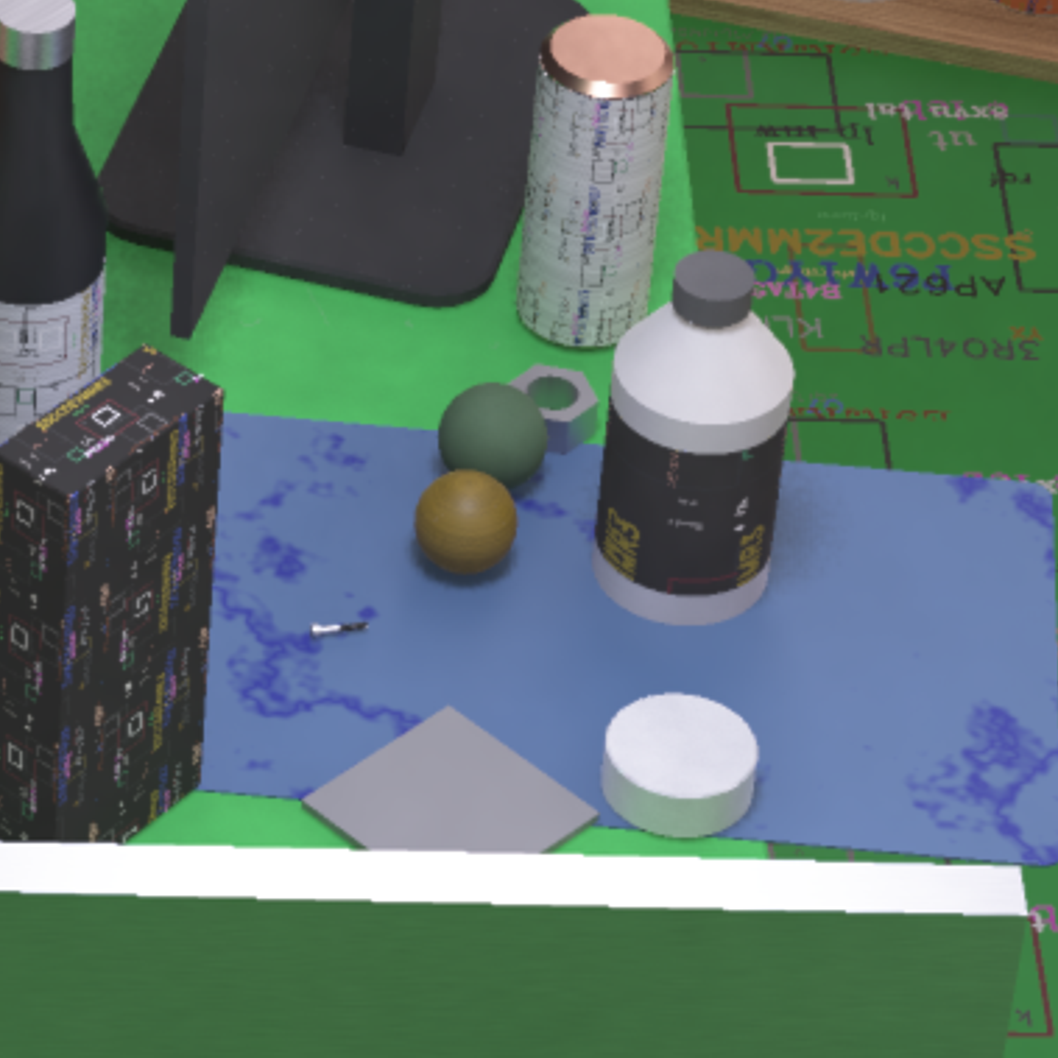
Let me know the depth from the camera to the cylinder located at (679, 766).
2.4 metres
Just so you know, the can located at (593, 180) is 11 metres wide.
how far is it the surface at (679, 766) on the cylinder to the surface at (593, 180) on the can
0.27 metres
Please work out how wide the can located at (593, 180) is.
That 11 metres doesn't fit this picture. I'd estimate 0.05 metres.
